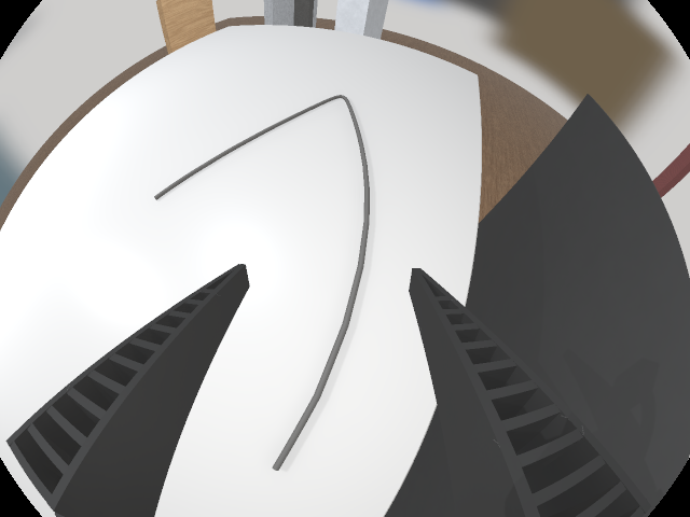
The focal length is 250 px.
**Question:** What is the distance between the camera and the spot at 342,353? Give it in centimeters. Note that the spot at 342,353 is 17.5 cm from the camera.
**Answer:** It's 17.5 cm.

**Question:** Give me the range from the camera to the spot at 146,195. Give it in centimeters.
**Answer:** 21.4 cm from the camera.

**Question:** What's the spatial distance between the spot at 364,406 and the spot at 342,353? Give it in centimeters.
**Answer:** It comes to 4.4 cm.

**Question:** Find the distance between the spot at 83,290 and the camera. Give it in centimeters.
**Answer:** 15.9 cm.

